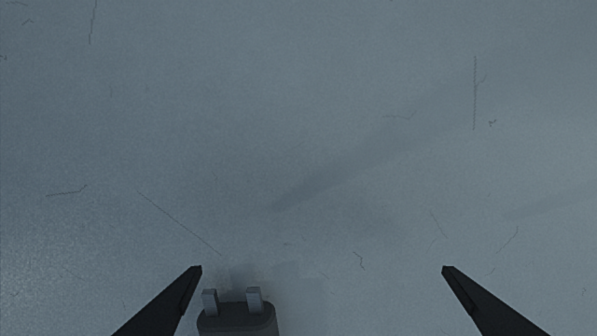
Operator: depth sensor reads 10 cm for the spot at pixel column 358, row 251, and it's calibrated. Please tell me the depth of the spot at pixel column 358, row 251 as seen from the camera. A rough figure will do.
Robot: 10 cm
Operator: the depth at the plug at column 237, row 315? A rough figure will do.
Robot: 10 cm
